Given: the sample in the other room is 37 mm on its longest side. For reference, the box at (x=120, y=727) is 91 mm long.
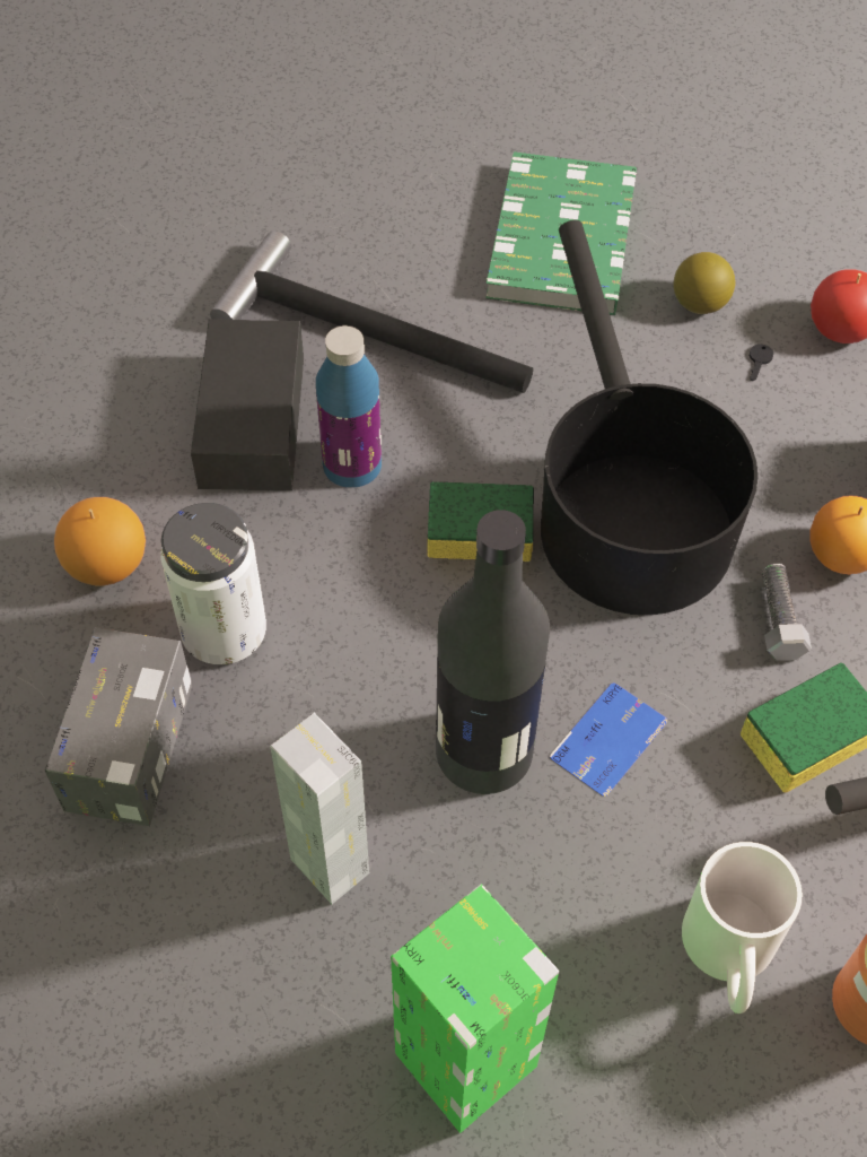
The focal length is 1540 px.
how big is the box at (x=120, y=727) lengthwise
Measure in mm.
91 mm.
